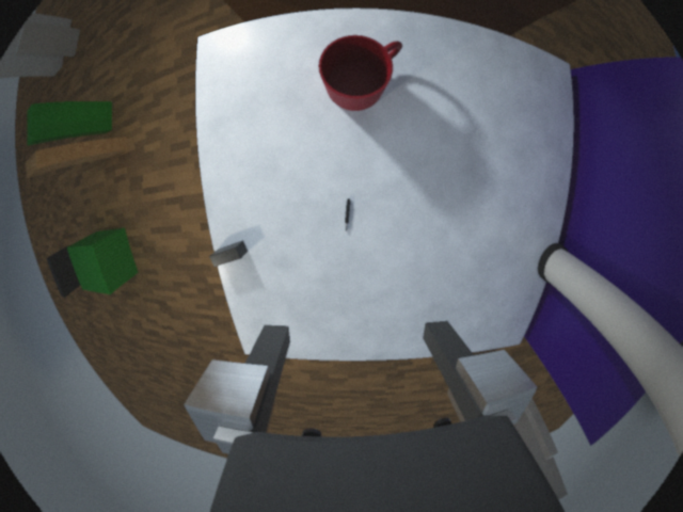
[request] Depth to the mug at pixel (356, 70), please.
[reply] It's 0.291 m away.
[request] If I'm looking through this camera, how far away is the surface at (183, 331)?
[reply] The surface at (183, 331) sits about 1.606 m away.
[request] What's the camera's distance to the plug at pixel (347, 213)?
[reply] Depth: 0.382 m.
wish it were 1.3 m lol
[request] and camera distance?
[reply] Estimated at 0.382 m.
